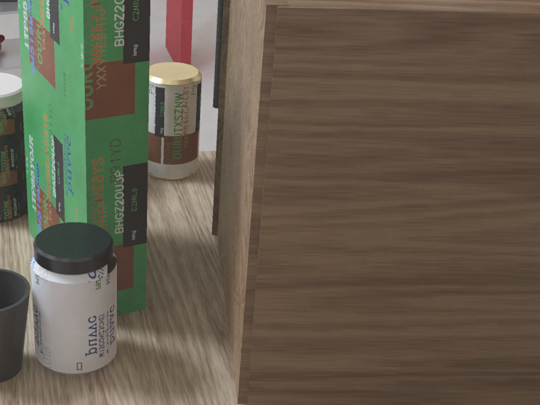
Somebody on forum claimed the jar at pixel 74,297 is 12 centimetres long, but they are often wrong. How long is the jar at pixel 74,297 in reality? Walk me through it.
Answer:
Depth ≈ 82.4 cm
Endpoints: (73, 222), (73, 374)
Apparent span = 374 − 222 = 152 px
Focal length ≈ 1010 px
Real span = depth × apparent span / focal length = 82.4 × 152 / 1010 = 12.4 cm
